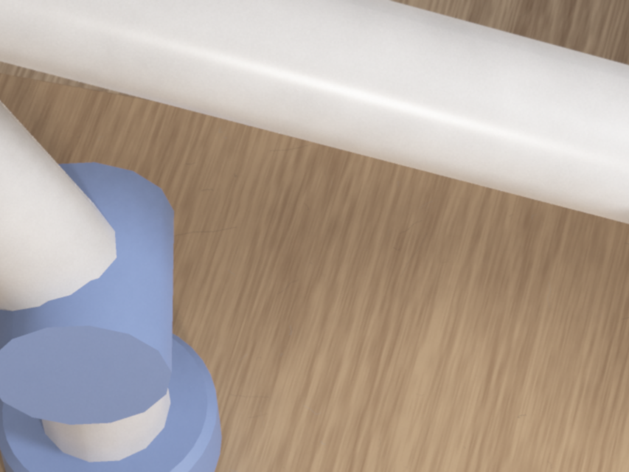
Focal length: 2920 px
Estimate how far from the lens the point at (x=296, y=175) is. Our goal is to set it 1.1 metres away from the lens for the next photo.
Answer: ~1.435 metres.
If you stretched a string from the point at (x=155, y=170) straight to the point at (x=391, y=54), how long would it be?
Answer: ~0.39 metres.
